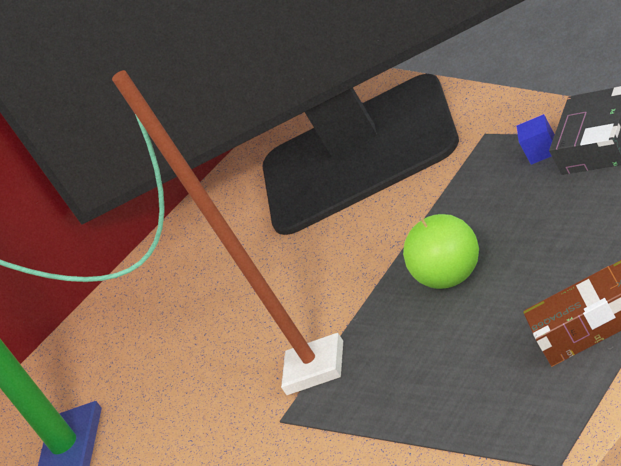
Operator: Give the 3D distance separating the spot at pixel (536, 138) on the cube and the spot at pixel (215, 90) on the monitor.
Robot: 0.35 metres
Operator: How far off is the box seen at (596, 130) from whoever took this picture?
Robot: 1.85 metres
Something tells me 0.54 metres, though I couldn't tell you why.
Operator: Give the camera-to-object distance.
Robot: 1.85 metres
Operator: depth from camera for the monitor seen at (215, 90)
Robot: 2.02 metres
